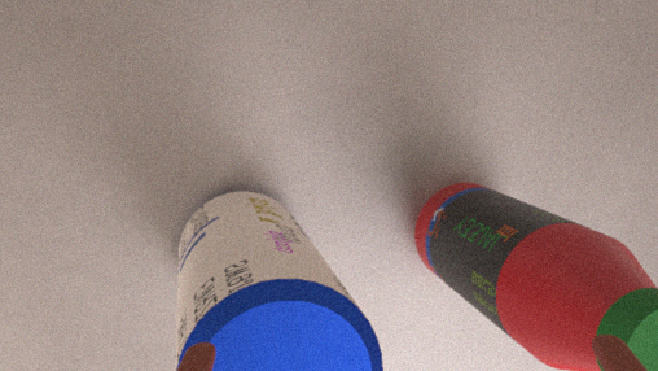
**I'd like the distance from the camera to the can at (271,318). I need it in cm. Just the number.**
16.7

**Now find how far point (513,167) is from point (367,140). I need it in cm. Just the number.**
7.2

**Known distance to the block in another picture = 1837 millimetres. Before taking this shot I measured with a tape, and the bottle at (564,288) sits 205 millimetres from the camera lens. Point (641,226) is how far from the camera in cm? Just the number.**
33.9

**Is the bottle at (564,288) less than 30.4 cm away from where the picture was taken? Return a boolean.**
True

